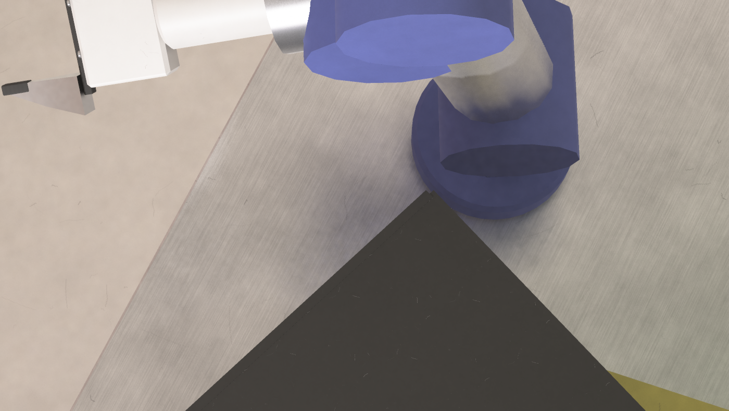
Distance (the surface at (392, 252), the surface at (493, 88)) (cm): 16
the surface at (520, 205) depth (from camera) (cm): 147
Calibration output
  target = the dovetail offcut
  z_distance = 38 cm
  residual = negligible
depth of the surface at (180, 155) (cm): 214
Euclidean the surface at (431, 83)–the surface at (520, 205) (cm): 12
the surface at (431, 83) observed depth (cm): 149
